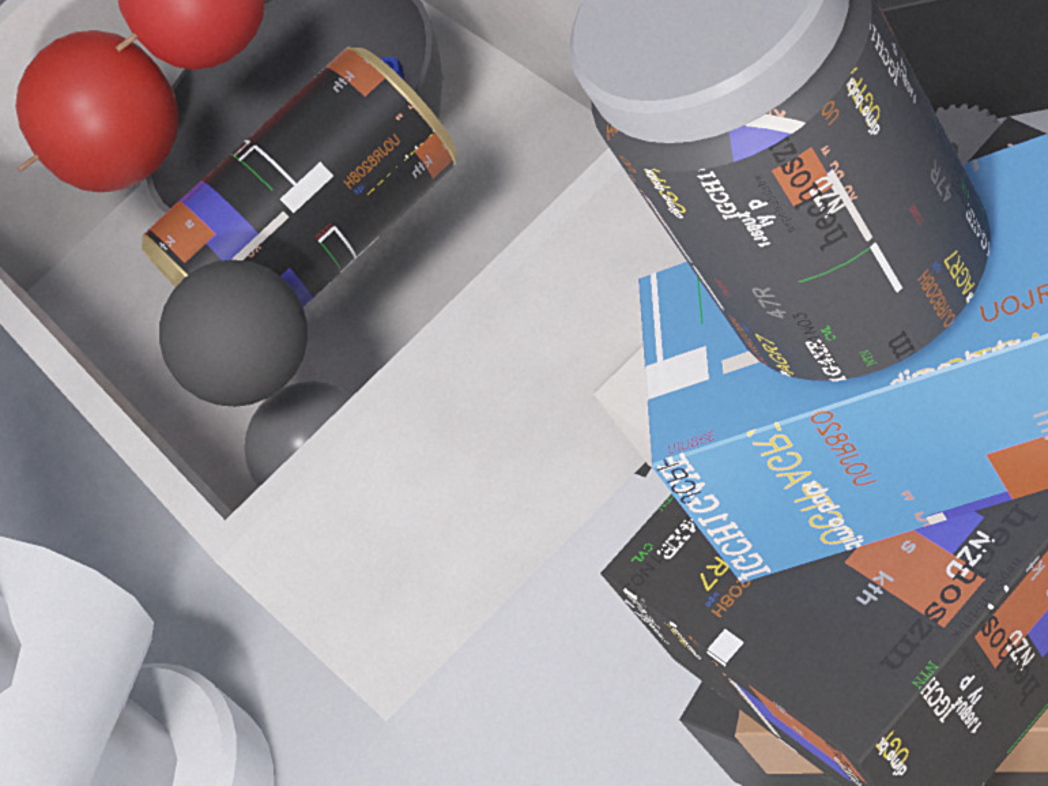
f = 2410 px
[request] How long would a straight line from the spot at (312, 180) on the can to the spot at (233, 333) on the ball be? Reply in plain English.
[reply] Around 8.8 cm.
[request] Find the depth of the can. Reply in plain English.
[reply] Estimated at 96 cm.
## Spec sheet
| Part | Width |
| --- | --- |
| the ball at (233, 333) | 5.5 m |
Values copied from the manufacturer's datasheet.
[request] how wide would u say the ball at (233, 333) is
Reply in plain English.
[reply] 5.5 m can't be right. It looks like about 5.5 cm.
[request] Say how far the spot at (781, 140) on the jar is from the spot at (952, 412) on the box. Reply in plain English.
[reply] That's roughly 11.2 cm.
